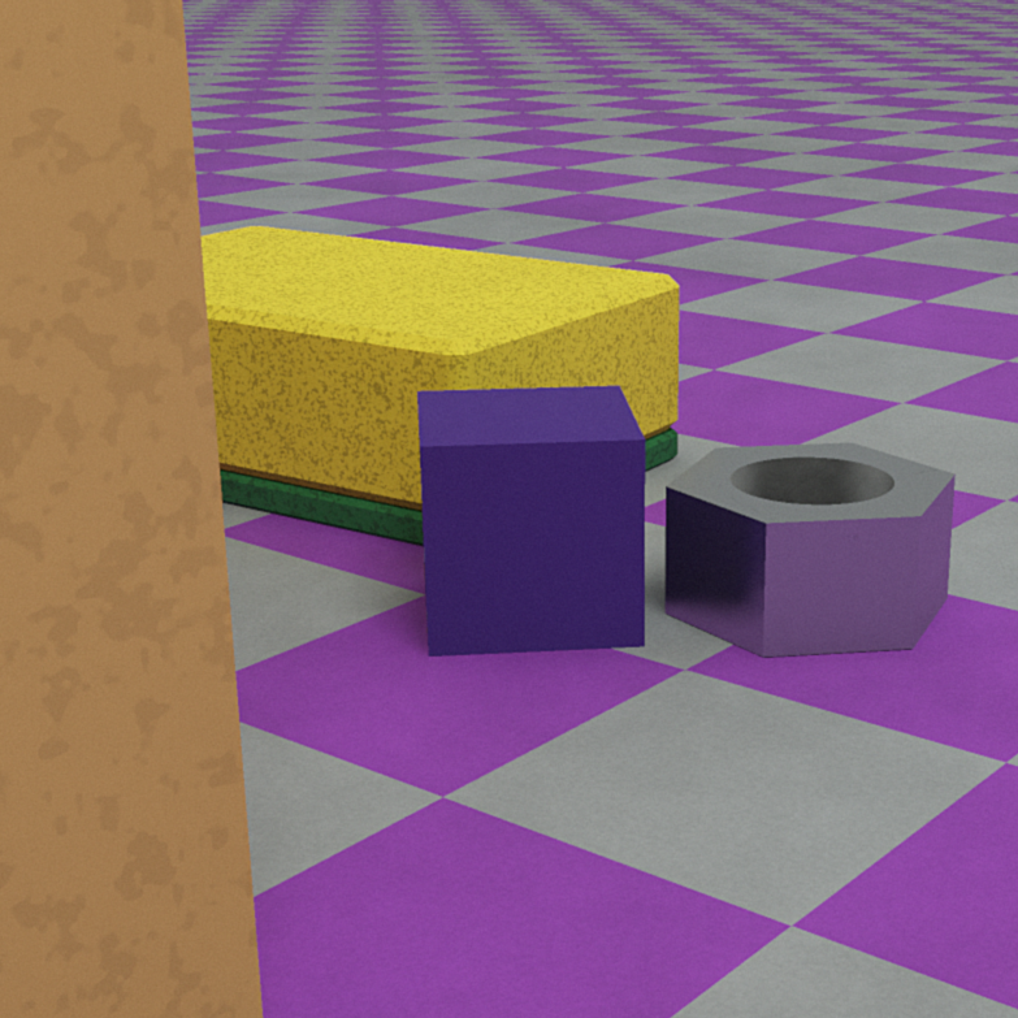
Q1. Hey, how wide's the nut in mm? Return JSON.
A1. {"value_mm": 42}

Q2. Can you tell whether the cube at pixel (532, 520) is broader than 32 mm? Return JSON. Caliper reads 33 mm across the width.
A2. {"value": true}

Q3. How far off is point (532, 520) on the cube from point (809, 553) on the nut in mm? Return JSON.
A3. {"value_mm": 42}

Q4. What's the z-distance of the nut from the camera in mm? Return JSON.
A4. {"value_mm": 278}

